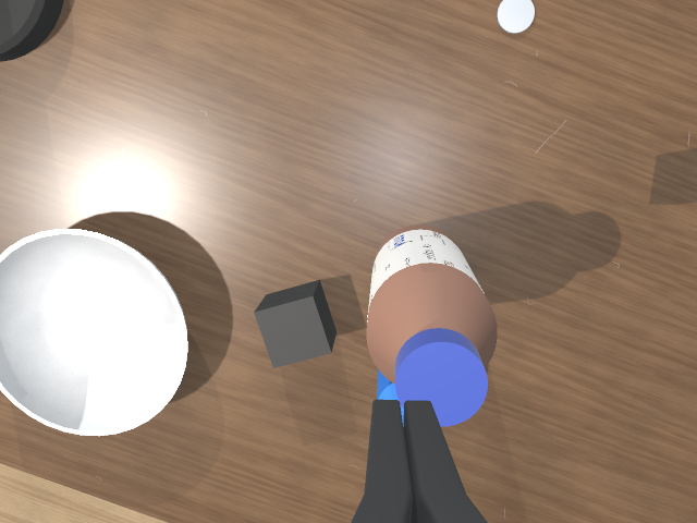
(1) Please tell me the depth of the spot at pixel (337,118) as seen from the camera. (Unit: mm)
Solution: approximately 327 mm
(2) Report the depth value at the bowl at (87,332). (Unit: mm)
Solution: approximately 362 mm
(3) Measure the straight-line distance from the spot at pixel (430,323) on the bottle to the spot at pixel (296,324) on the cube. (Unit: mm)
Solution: approximately 124 mm
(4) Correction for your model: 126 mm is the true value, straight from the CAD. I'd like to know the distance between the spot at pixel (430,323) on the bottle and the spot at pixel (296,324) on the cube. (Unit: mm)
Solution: 126 mm
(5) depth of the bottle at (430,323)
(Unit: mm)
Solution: approximately 215 mm
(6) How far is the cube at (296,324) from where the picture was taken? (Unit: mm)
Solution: approximately 327 mm
